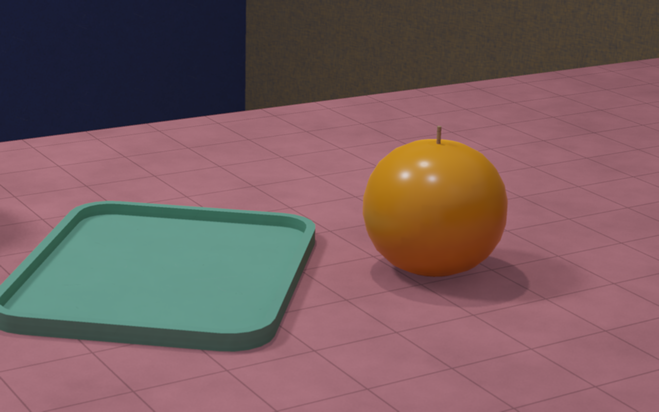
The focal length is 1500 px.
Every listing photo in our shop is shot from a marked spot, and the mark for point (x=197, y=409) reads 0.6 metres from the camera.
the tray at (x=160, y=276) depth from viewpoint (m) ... 0.73
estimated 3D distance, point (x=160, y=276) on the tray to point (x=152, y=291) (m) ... 0.02
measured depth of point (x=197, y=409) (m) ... 0.6
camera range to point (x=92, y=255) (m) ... 0.75
